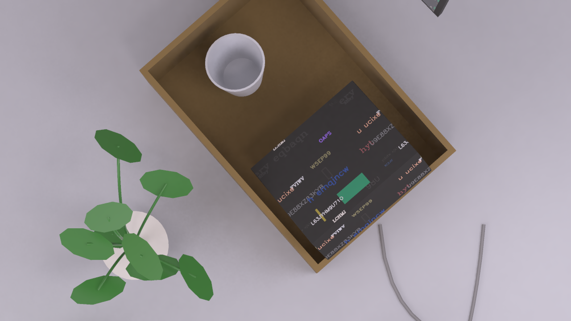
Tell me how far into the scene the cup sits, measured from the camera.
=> It's 2.9 meters away.
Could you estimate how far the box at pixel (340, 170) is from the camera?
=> The camera is 2.7 meters from the box at pixel (340, 170).
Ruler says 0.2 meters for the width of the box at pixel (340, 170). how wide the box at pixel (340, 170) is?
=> 0.2 meters, going by the figure you gave.
